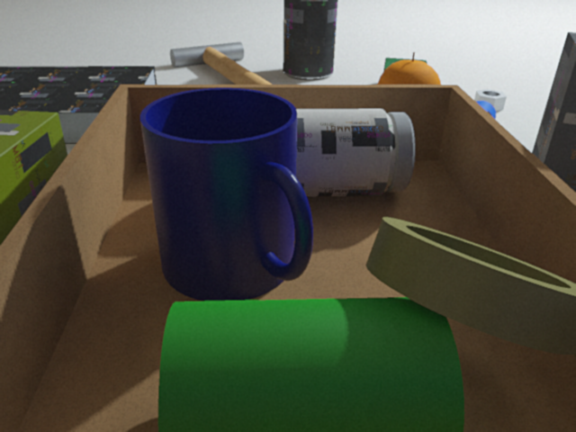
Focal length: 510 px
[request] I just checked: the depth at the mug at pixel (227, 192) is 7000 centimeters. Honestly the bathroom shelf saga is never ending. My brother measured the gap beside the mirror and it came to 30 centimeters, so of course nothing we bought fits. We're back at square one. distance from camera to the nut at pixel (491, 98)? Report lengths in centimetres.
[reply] ~60.9 centimeters
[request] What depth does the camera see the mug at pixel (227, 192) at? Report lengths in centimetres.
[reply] It looks closer to 27.1 centimeters, so I'd double-check that 7000 centimeters.
